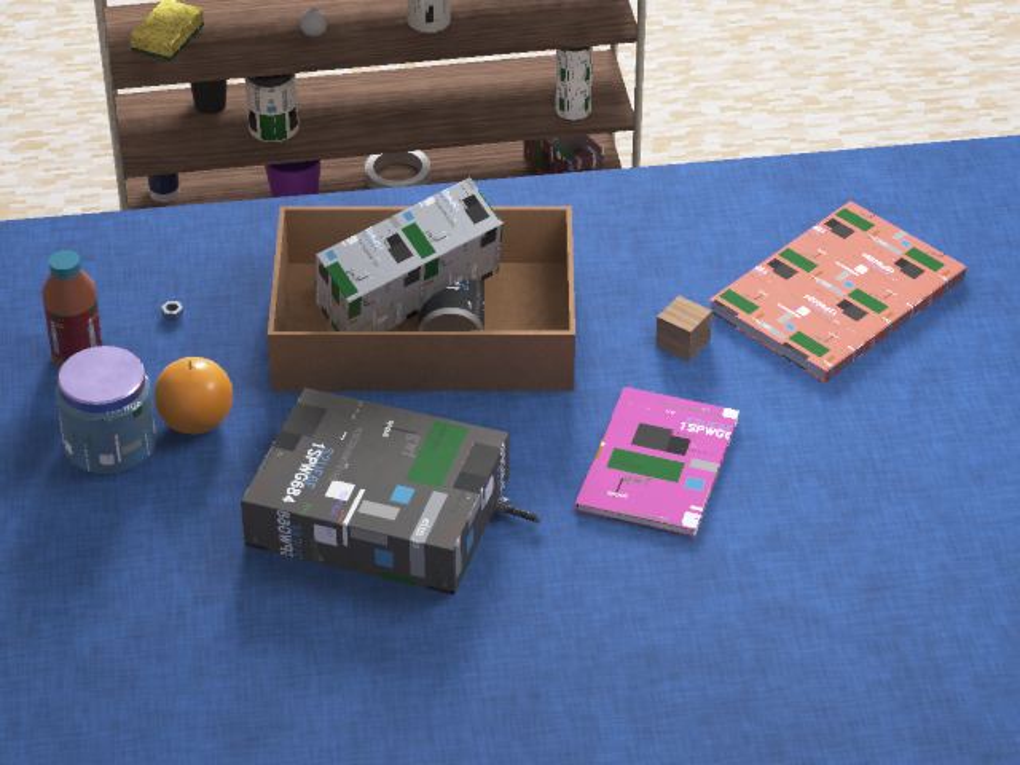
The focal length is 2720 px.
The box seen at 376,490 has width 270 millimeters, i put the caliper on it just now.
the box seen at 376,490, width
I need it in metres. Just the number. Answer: 0.27
